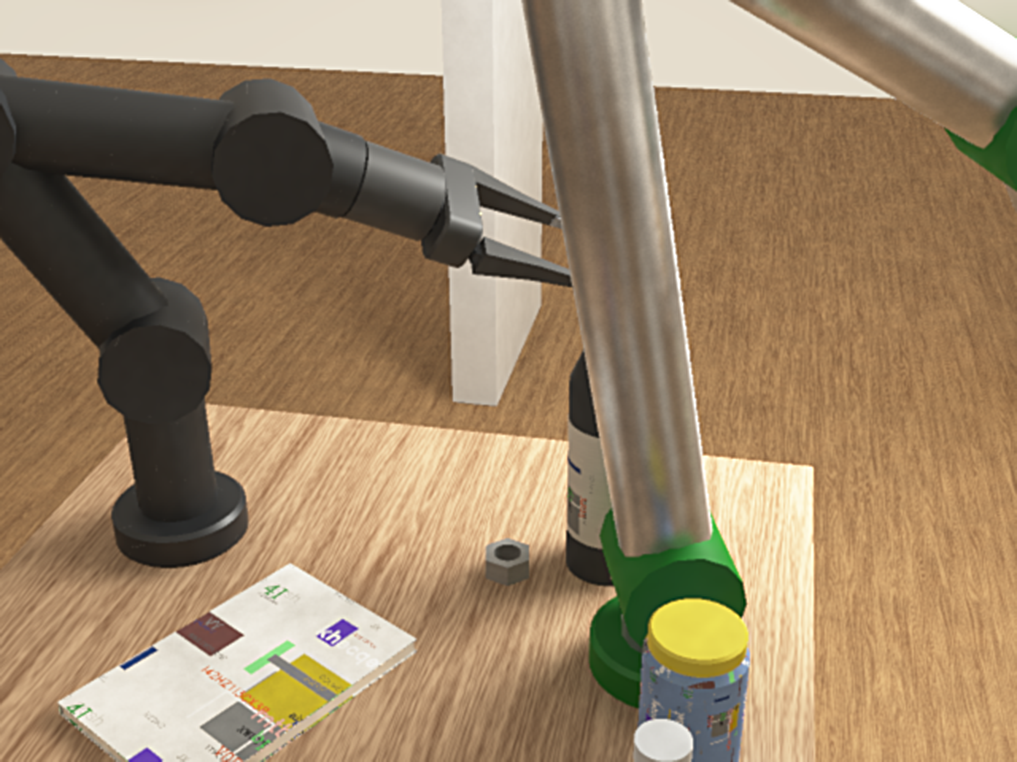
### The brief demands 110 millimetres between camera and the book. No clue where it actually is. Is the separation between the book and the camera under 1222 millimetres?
Yep.

